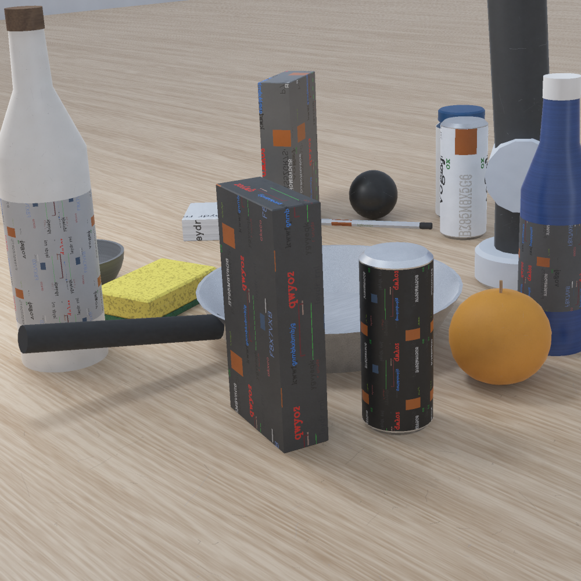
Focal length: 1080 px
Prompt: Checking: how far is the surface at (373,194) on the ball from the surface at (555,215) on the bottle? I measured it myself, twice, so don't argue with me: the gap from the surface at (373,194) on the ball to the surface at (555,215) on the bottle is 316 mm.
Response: No need to estimate: it's 316 mm.

